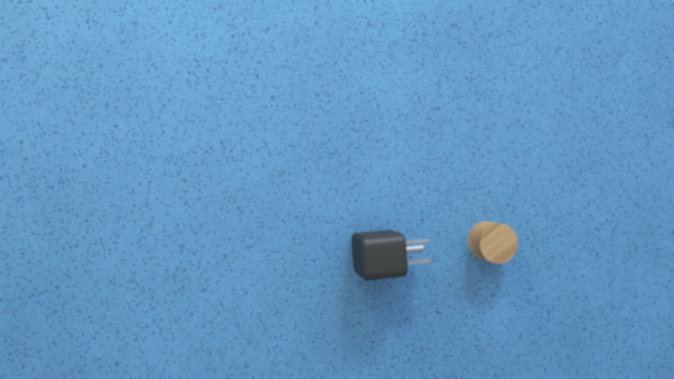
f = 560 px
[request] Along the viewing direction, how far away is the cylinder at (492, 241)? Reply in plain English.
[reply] 37 cm or so.
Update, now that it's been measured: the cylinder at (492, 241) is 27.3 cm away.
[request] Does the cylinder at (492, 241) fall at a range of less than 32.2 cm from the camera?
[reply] yes
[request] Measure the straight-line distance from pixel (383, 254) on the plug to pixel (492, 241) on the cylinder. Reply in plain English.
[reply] It comes to 5.9 cm.
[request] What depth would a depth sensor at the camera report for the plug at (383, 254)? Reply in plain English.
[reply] 25.1 cm.
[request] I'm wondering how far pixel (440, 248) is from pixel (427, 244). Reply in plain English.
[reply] 0.8 cm
